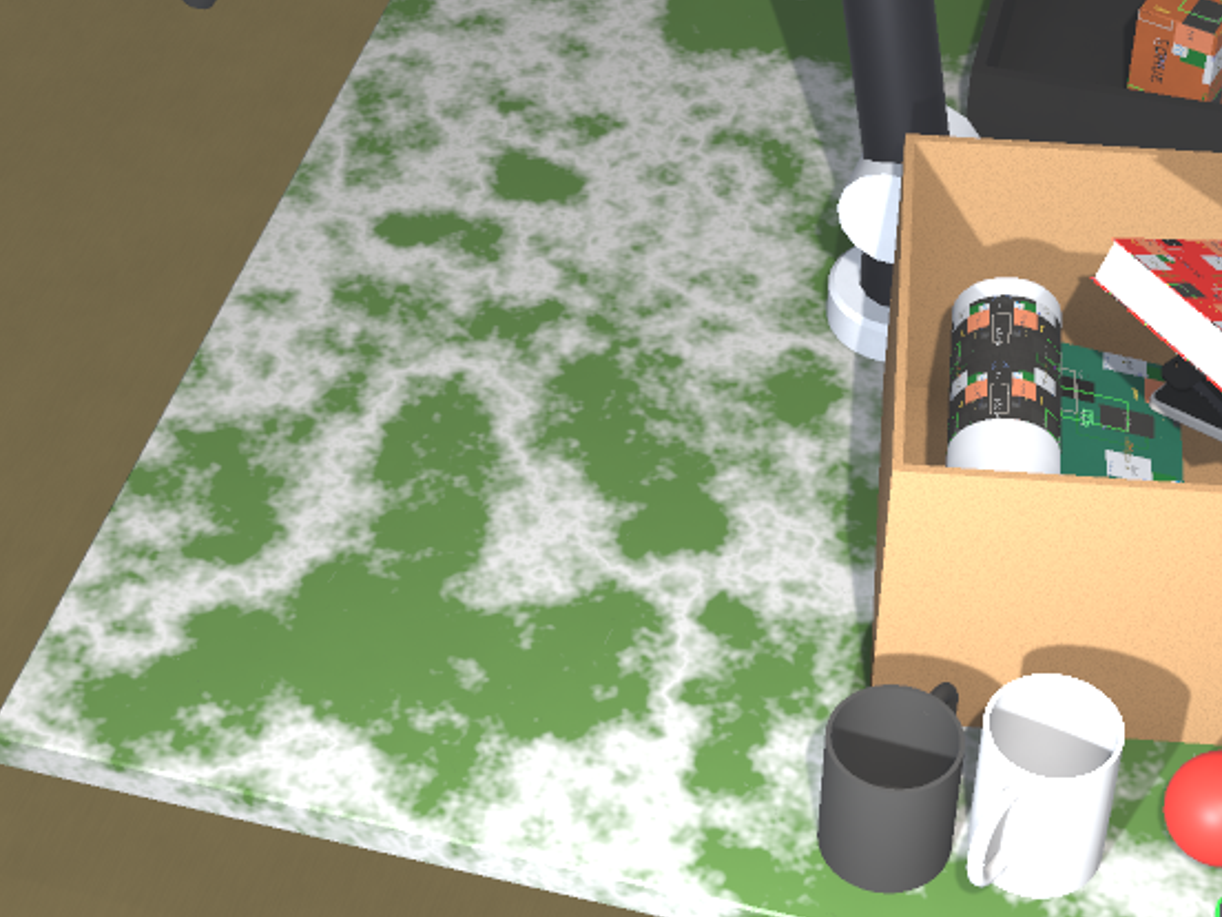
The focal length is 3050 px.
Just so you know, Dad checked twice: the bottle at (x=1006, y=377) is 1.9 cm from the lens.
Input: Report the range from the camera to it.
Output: About 1.88 m, going by the photo. Is 1.9 cm a typo?
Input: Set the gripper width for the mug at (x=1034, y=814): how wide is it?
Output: 0.08 m
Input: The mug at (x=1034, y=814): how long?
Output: 0.13 m
